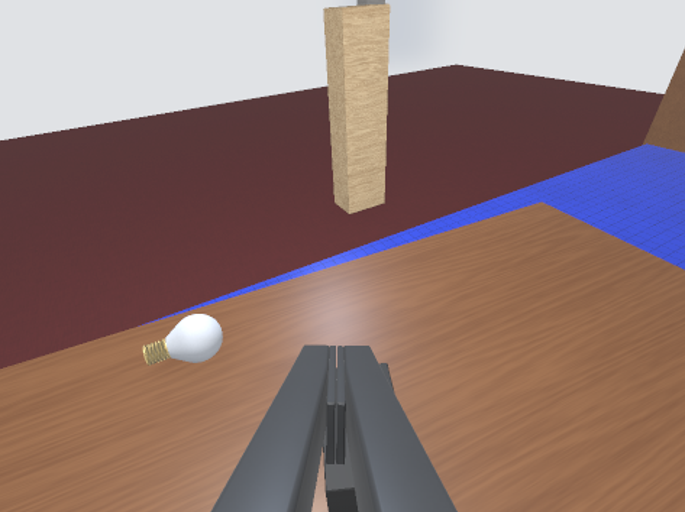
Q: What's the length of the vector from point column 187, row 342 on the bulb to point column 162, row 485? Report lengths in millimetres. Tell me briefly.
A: Close to 76 mm.
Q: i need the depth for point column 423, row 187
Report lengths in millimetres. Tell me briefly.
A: Approximately 2162 mm.
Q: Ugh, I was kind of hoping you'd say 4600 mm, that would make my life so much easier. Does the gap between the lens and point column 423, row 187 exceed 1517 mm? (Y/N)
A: Y
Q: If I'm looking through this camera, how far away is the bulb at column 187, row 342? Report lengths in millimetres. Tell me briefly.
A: About 228 mm.
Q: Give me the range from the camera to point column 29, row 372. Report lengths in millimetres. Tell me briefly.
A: Maybe 245 mm.
